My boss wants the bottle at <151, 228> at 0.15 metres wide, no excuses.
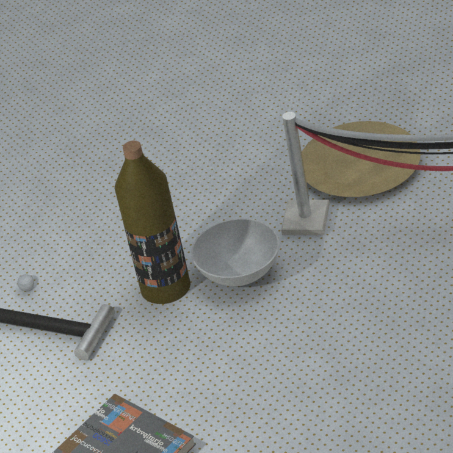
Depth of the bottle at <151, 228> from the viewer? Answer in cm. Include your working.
Real span ≈ 8.5 cm
Opposite edges: (125, 228), (174, 215)
Apparent span = √((174 - 125)² + (228 - 215)²) = 51 px
Focal length ≈ 1630 px
Depth = focal length · real span / apparent span = 1630 · 8.5 / 51 = 271.7 cm
